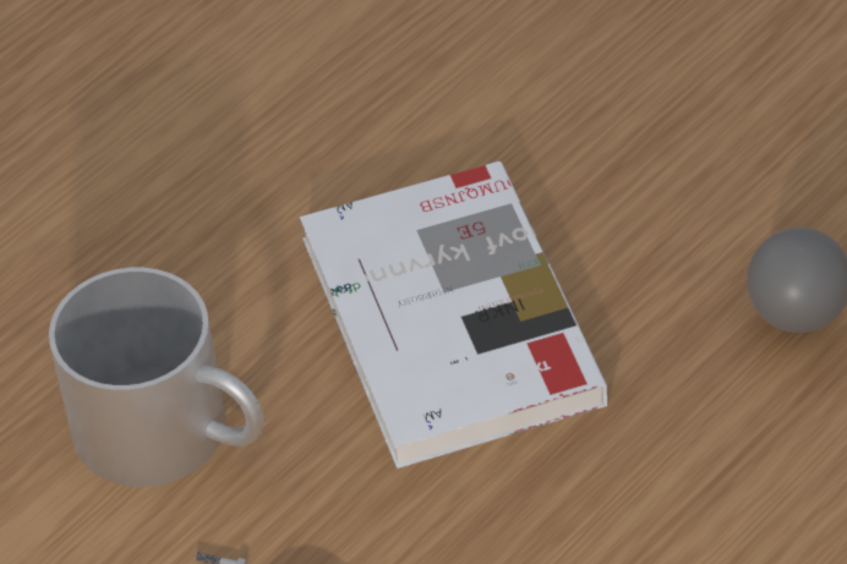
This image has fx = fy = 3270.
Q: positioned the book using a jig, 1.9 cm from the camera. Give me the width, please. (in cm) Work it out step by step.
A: 1.9 cm can't be right, so I'll go by the picture.
Distance ~ 190.8 cm
Edges: (350, 353), (552, 270)
Size in the image = sqrt((552 - 350)**2 + (353 - 270)**2) = 218 px
Actual size = distance * size in the image / focal length = 190.8 * 218 / 3270 = 12.7 cm
